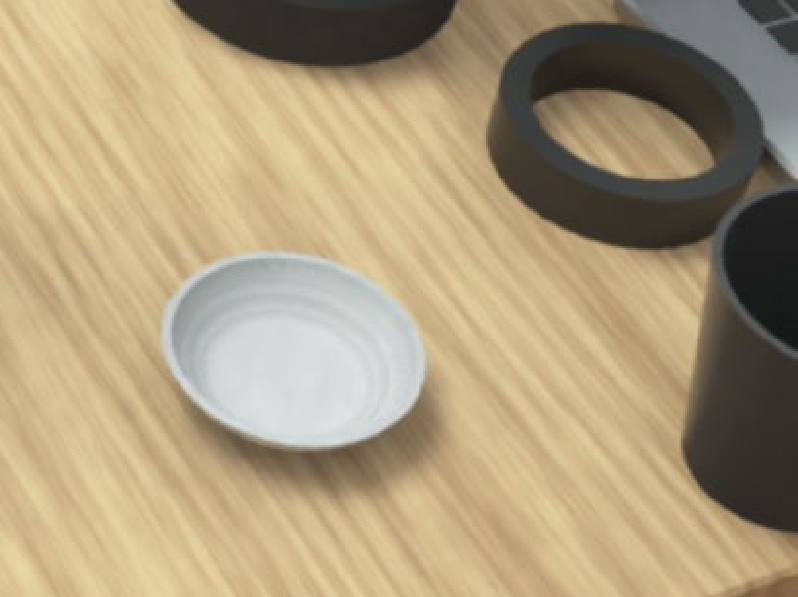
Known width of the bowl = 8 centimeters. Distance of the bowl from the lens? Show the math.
Physical span ≈ 8.0 cm, as given
Opposite edges: (164, 351), (422, 351)
Span in the image = 422 - 164 = 258 px
Focal length ≈ 2540 px
Distance = focal length · physical span / span in the image = 2540 · 8.0 / 258 = 78.8 cm
